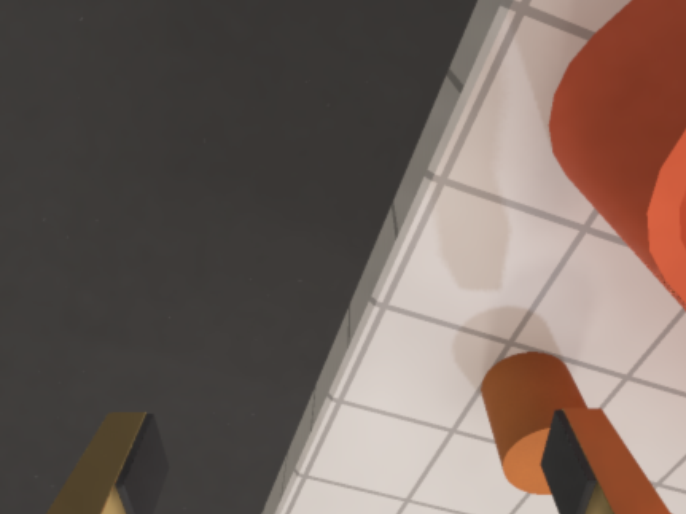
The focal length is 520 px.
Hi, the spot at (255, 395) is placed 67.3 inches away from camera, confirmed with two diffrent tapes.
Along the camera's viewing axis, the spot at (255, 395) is 67.3 inches out.
